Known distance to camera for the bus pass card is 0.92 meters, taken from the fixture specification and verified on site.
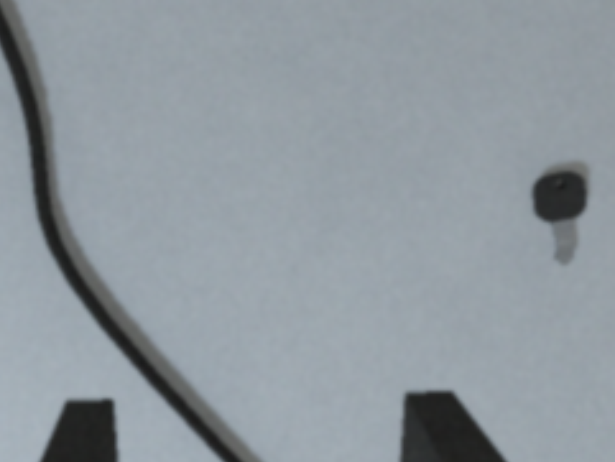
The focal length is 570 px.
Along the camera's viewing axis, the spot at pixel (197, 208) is 0.227 meters out.
